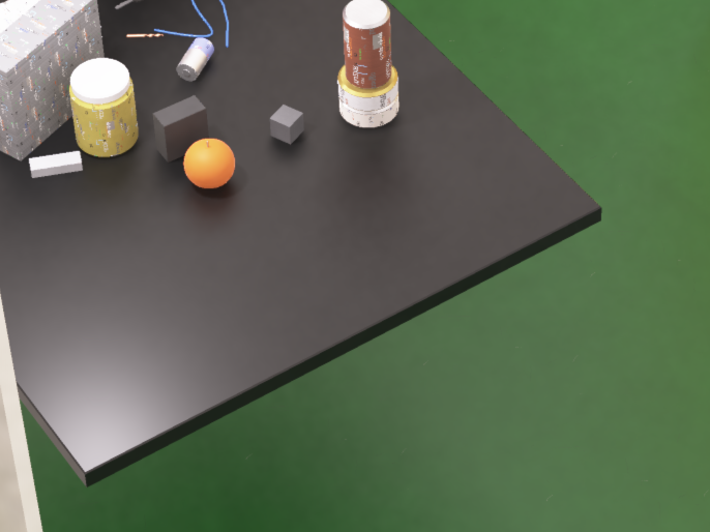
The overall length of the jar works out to 0.14 metres.
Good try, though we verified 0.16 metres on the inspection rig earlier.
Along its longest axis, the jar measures 0.16 metres.
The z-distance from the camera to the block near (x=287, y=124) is 4.47 metres.
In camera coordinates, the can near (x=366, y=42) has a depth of 4.39 metres.
